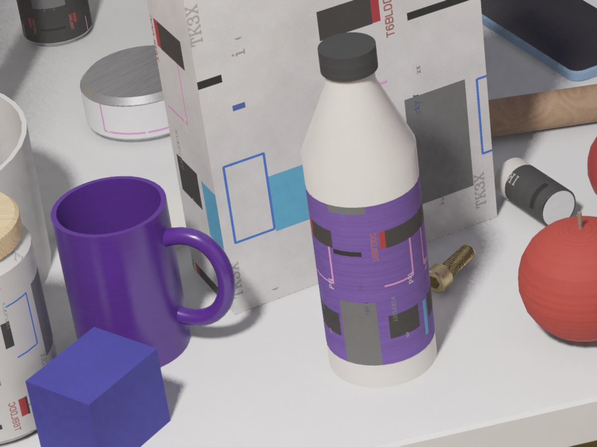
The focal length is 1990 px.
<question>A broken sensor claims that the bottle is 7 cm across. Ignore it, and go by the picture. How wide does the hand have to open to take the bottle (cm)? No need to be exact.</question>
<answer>6</answer>
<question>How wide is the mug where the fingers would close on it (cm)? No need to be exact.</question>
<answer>9</answer>
